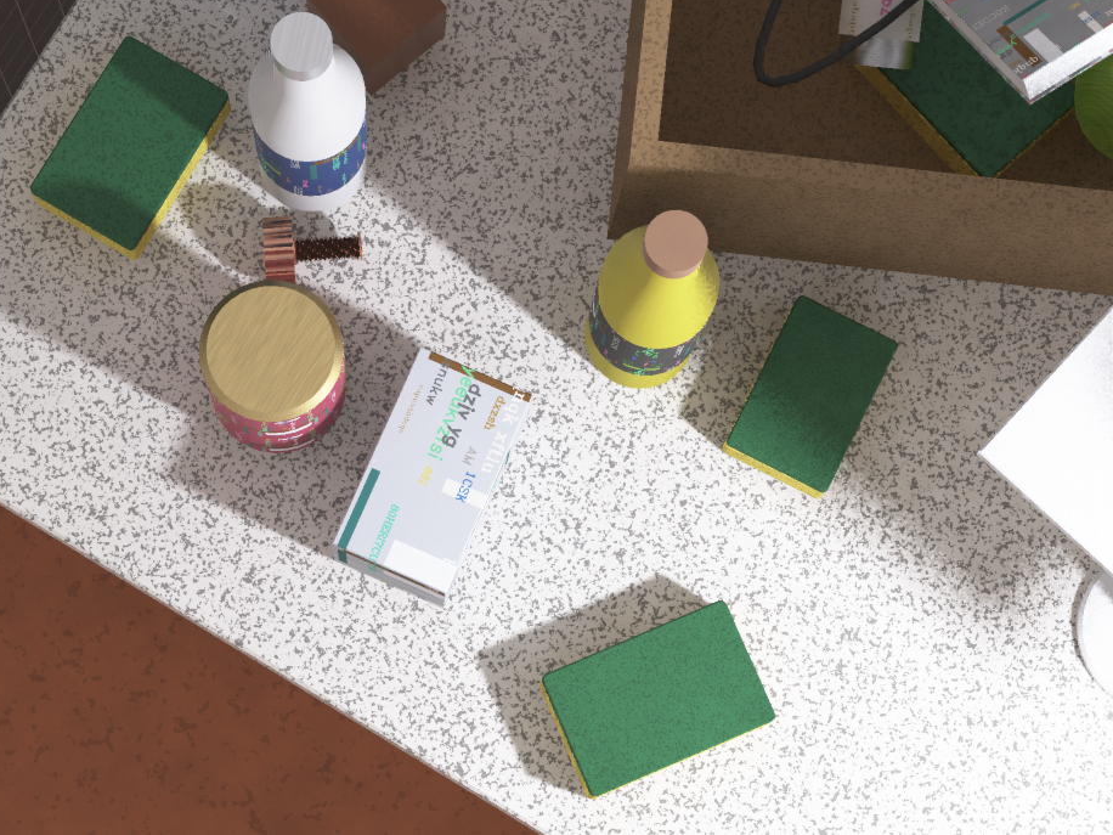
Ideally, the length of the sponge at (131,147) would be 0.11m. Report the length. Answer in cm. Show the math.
Distance from the camera ≈ 172.0 cm
Edges: (80, 228), (181, 66)
Apparent size = √((181 - 80)² + (228 - 66)²) = 191 px
Focal length ≈ 3160 px
True size = distance from the camera × apparent size / focal length = 172.0 × 191 / 3160 = 10.4 cm
